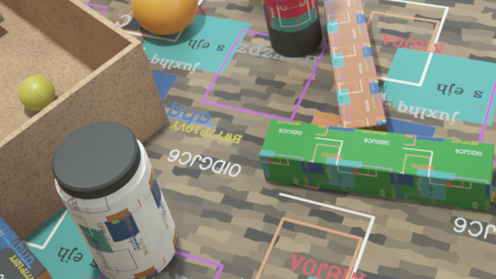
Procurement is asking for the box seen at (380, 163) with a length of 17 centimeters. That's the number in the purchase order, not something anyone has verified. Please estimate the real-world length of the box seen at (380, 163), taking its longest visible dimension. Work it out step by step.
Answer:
Distance from the camera ≈ 76.7 cm
Opposite edges: (260, 151), (492, 177)
Size in pixels = √((492 - 260)² + (177 - 151)²) = 233 px
Focal length ≈ 840 px
Real size = distance from the camera · size in pixels / focal length = 76.7 · 233 / 840 = 21.3 cm
